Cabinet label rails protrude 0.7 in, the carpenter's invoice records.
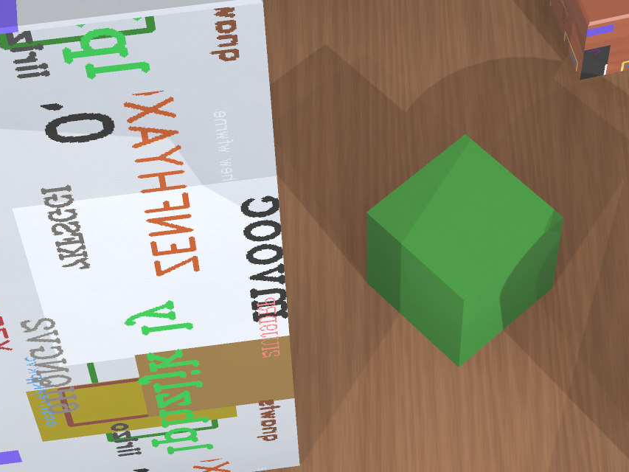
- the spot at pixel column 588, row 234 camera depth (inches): 22.6
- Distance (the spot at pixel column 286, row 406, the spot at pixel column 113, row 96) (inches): 5.8
